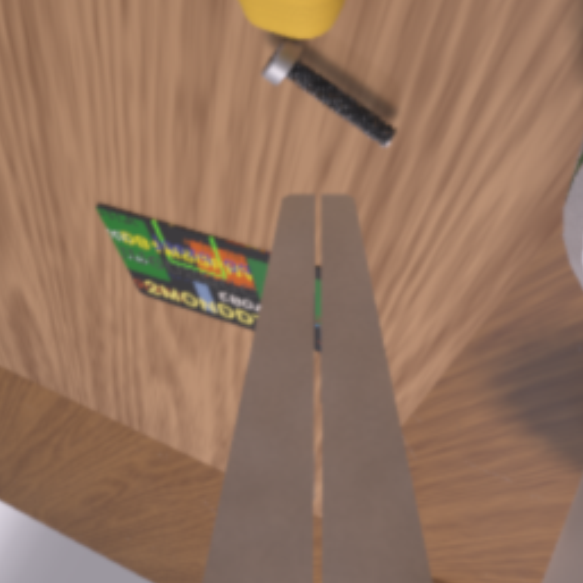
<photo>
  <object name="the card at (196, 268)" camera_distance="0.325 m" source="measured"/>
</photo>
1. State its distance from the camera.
0.325 m.
